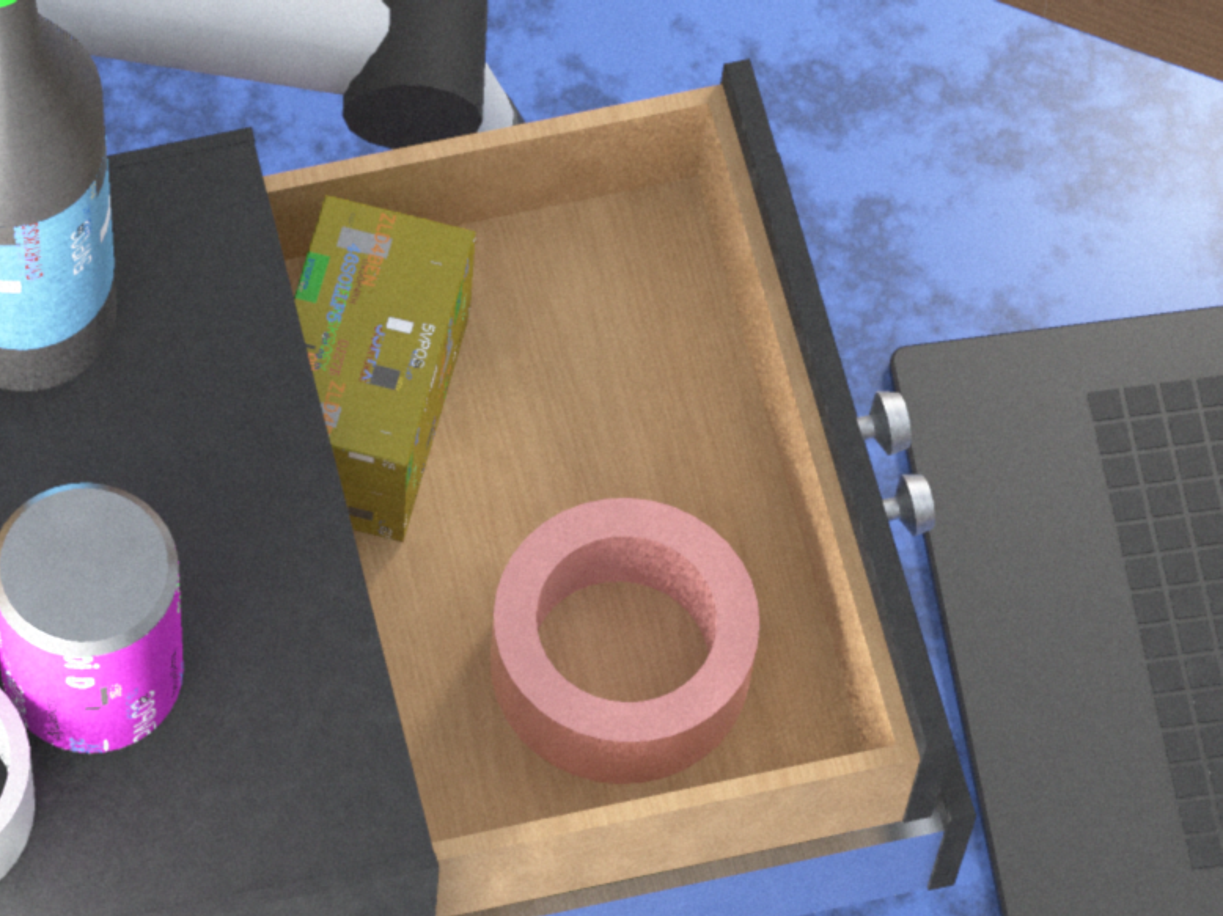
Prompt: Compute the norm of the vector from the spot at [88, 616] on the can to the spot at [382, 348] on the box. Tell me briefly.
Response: ~0.8 feet

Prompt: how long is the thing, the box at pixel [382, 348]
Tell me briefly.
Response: Approximately 0.4 feet.

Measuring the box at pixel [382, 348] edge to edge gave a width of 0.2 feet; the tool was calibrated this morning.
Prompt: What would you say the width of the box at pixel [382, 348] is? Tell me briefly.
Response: 0.2 feet, as you mentioned.

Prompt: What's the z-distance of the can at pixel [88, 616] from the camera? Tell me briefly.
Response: The camera is 6.8 feet from the can at pixel [88, 616].

